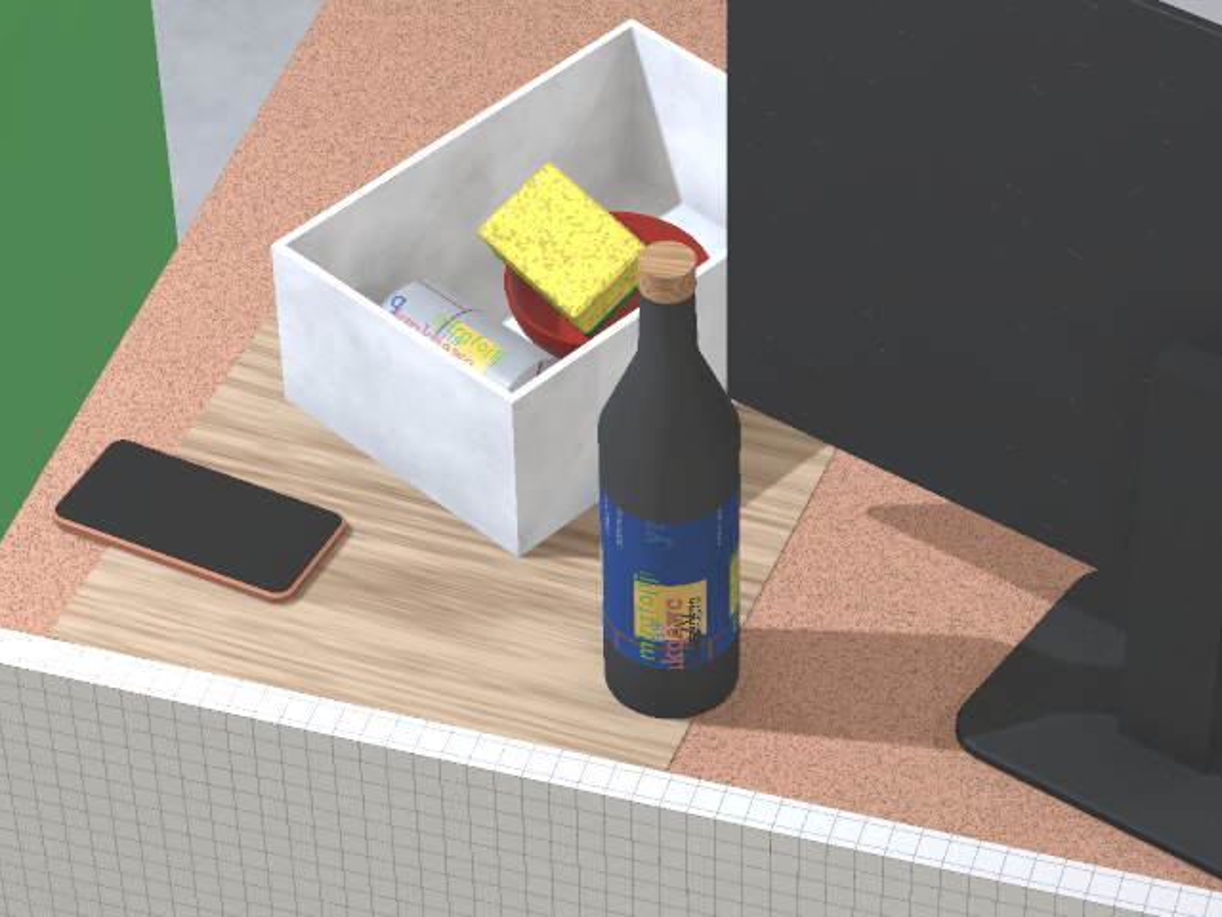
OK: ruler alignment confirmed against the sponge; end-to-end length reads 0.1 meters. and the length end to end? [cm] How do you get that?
Physical span = 10.0 cm (given)
There's nothing to calculate: the length is 10.0 cm.
